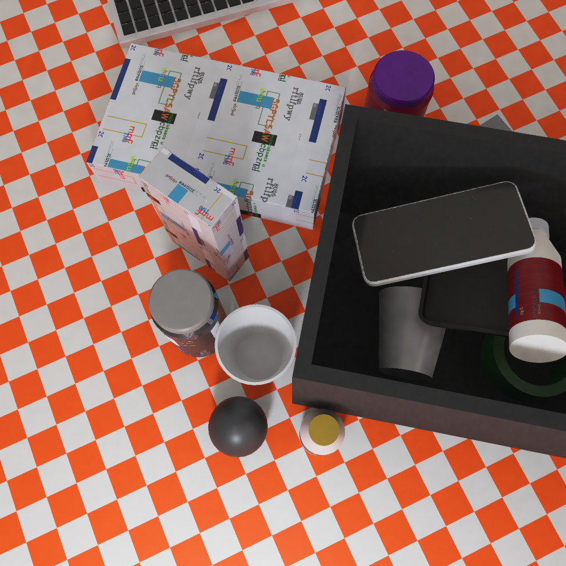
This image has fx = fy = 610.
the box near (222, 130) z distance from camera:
0.75 m.
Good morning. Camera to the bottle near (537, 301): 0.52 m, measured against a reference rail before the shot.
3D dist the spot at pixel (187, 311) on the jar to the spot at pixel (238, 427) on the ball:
0.14 m.
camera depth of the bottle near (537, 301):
0.52 m.
